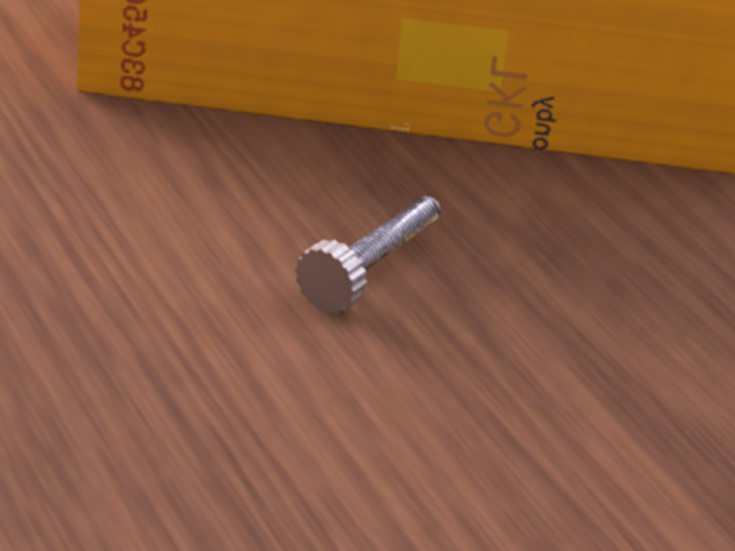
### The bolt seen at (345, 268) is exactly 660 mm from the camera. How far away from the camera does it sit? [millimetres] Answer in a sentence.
The depth is 660 mm.

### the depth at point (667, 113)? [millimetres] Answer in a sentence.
The depth is 748 mm.

